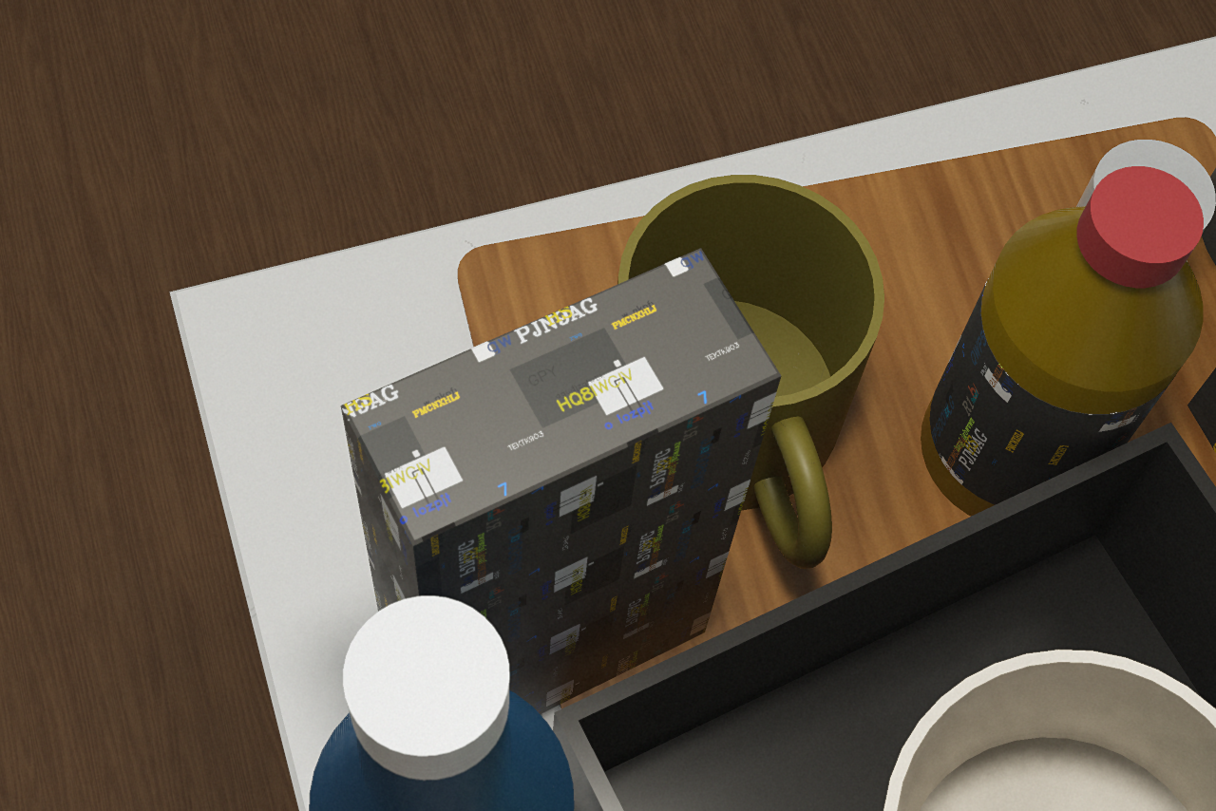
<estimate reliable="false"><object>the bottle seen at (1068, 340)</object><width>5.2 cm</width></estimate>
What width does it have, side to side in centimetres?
approximately 5.9 centimeters
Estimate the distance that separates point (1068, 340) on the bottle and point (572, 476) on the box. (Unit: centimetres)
approximately 16.9 centimeters
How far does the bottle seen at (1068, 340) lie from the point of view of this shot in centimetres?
approximately 50.5 centimeters
